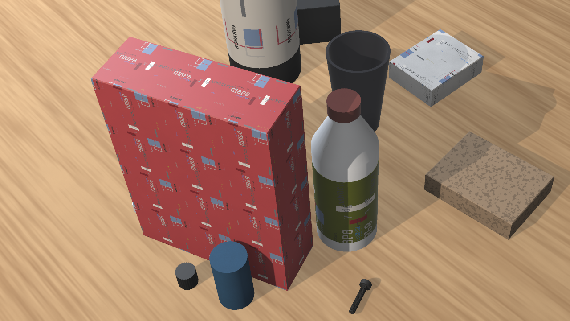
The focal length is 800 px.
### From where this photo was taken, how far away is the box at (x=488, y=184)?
82.1 centimetres

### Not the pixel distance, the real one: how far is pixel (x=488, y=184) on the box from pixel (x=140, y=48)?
37.7 centimetres

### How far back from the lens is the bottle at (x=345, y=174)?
72.1 centimetres

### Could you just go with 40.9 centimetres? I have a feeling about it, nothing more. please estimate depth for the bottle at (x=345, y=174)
72.1 centimetres

